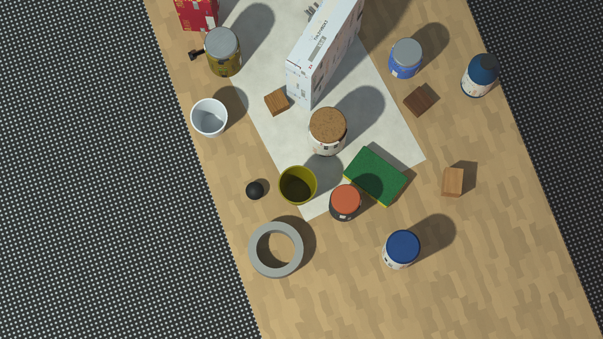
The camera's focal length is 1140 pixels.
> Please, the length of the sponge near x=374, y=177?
0.11 m.
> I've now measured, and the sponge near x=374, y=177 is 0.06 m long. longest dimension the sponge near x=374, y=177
0.06 m.
